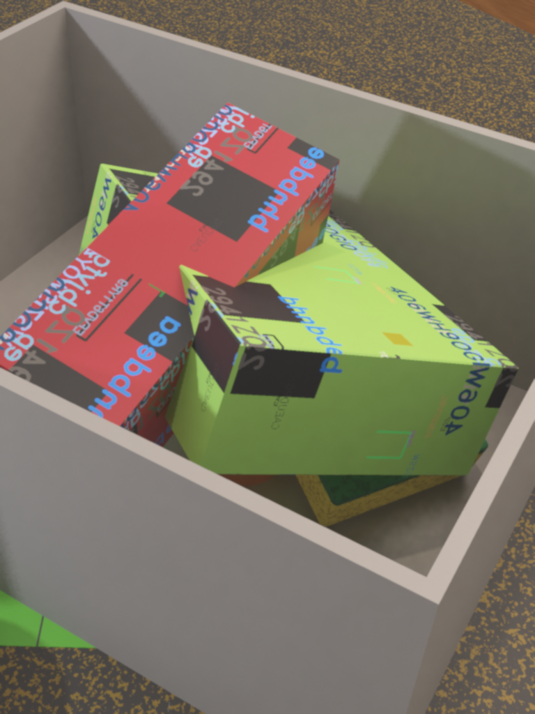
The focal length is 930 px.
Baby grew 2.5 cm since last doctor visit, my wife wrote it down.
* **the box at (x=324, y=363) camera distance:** 38.9 cm
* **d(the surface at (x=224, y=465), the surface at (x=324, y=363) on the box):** 6.1 cm
